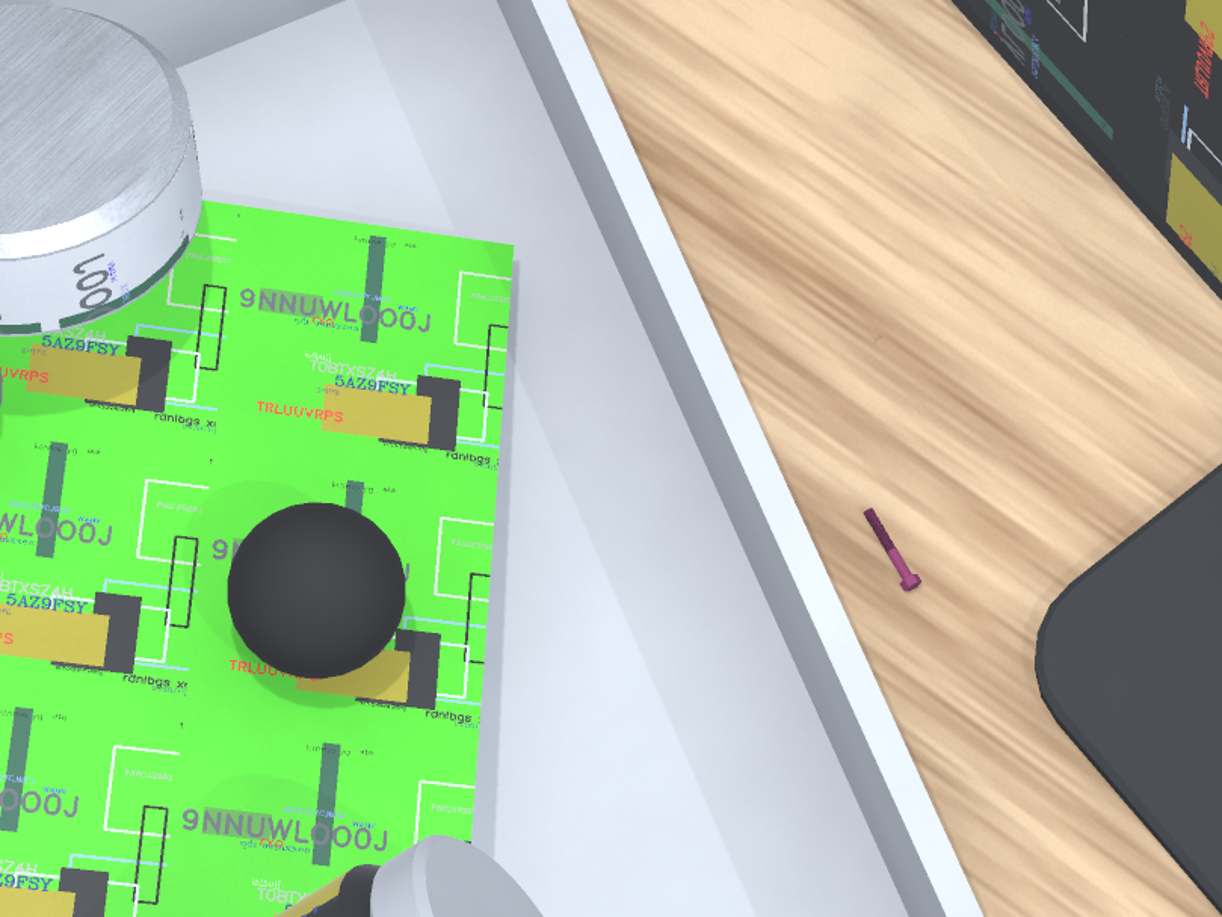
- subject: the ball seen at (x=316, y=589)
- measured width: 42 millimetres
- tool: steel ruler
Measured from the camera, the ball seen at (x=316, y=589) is 951 millimetres away.
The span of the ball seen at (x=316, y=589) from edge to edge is 42 millimetres.
